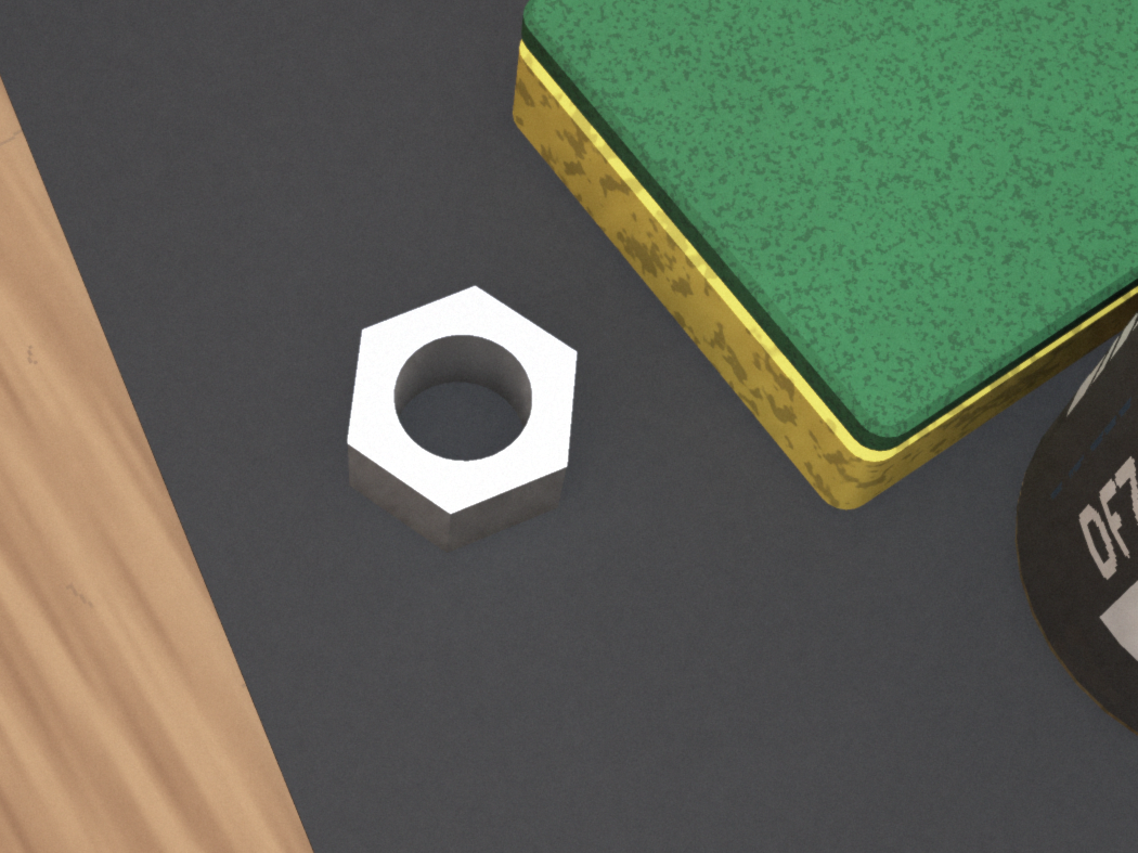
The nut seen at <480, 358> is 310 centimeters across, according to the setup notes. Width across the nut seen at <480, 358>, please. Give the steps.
310 centimeters can't be right, so I'll go by the picture.
Distance from the camera ≈ 23.7 cm
Endpoints: (352, 410), (570, 428)
Span in the image = √((570 − 352)² + (428 − 410)²) = 219 px
Focal length ≈ 2020 px
True span = distance from the camera × span in the image / focal length = 23.7 × 219 / 2020 = 2.6 cm
